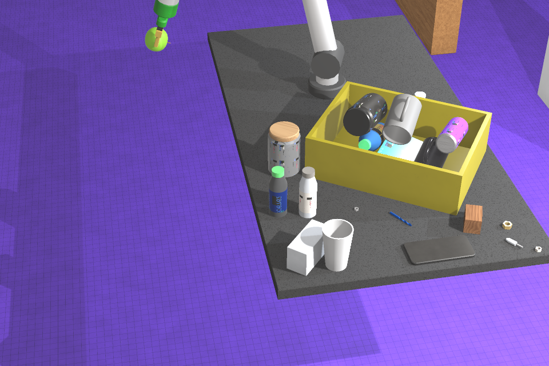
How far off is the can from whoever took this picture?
2.26 m

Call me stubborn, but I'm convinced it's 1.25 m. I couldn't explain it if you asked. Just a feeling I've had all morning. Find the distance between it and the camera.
2.26 m

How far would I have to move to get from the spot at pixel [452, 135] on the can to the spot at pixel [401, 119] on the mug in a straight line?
0.14 m

